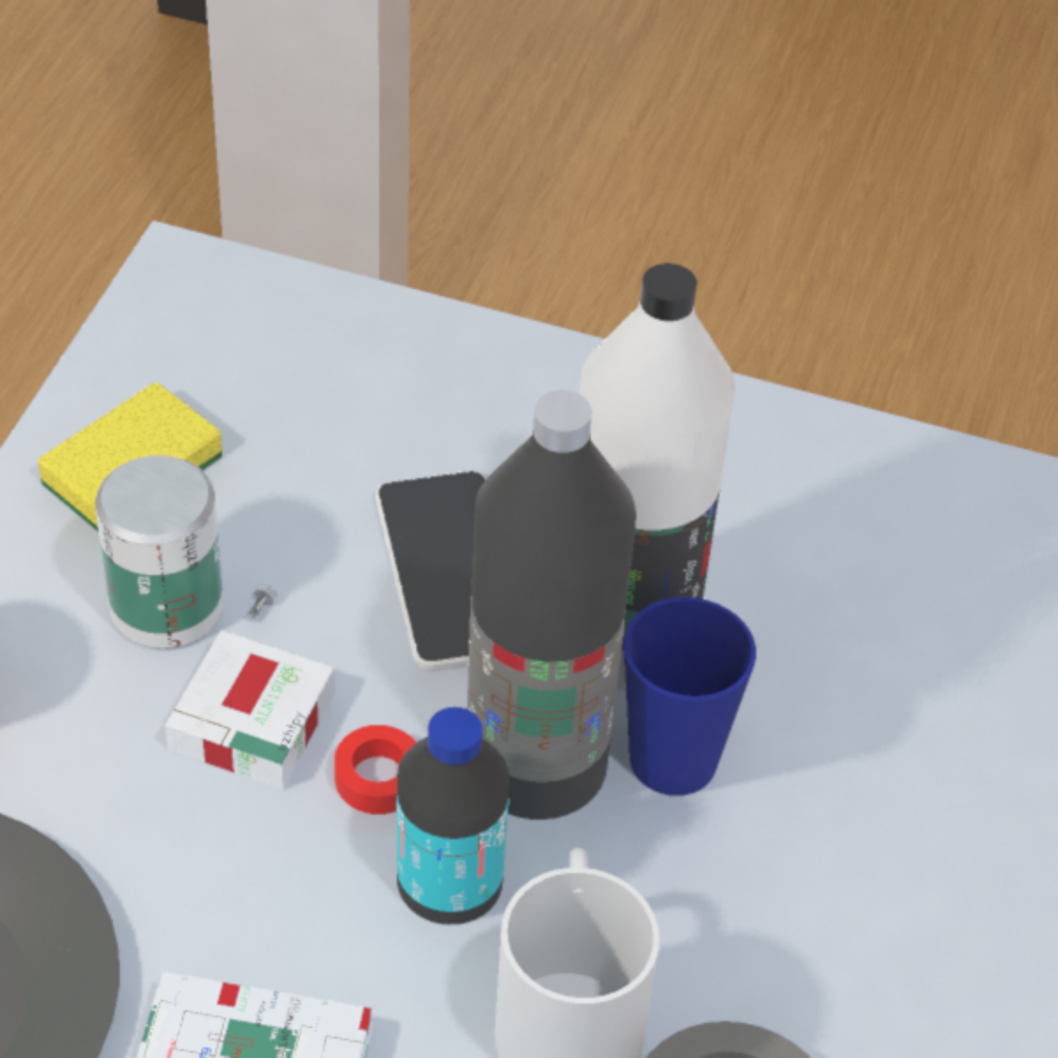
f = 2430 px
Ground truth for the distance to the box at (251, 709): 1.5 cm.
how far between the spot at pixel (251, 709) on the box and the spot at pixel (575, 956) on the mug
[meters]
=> roughly 0.26 metres
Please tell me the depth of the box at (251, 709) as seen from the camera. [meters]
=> About 1.5 metres, going by the photo. Is 1.5 cm a typo?
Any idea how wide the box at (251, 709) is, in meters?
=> roughly 0.08 metres
